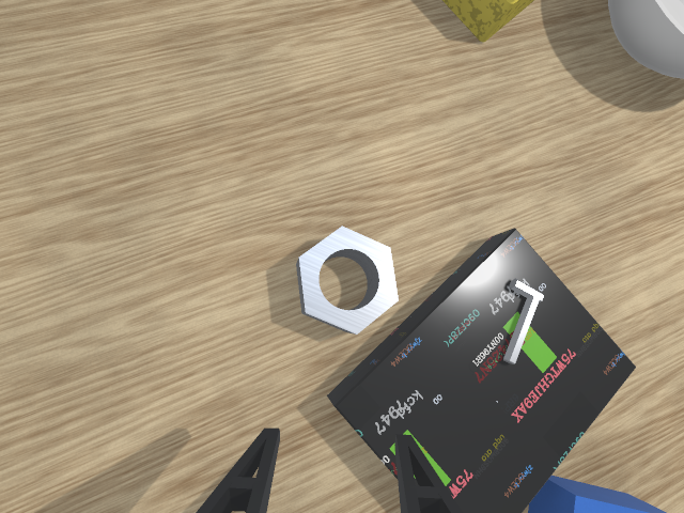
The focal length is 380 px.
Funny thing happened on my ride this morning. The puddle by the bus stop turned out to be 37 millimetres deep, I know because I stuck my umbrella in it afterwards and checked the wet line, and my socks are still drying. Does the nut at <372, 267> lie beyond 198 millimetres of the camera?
no
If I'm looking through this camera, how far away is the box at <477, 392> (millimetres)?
~154 millimetres
